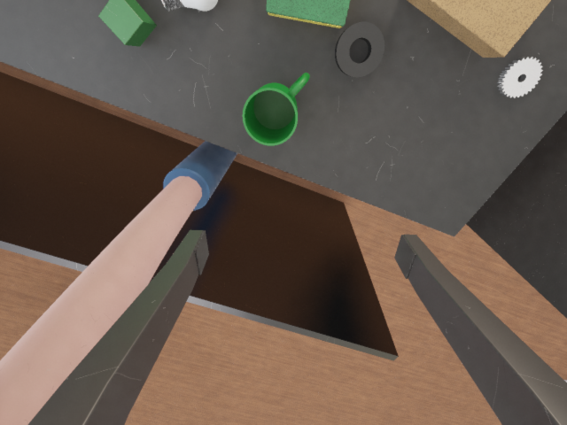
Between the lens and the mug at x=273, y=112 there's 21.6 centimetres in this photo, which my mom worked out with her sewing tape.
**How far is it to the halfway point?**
10.8 centimetres.

